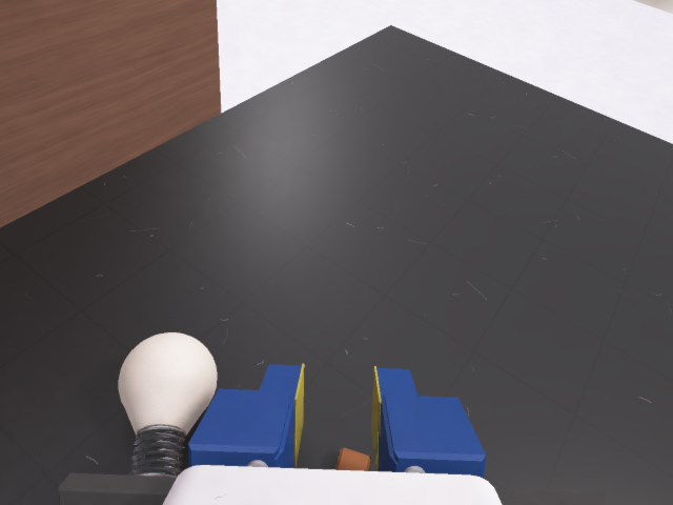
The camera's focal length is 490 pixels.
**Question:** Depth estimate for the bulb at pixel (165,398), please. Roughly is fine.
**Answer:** 7 inches.

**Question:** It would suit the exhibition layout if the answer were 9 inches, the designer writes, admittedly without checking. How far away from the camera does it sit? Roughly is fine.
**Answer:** 7 inches.

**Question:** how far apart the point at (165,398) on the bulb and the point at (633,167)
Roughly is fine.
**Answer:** 14 inches.

